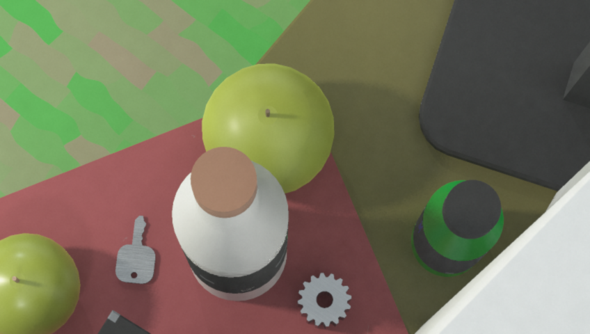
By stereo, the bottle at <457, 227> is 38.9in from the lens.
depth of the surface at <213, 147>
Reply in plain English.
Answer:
Measured from the camera, the surface at <213, 147> is 42.7in away.
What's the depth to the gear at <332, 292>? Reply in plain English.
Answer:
Seen from the camera, the gear at <332, 292> lies at a depth of 43.7in.
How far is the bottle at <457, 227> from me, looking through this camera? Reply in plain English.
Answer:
The bottle at <457, 227> sits 38.9in from the camera.
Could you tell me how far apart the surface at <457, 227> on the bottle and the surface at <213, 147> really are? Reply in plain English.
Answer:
Measured in 3D, the distance from the surface at <457, 227> on the bottle to the surface at <213, 147> is 8.1in.
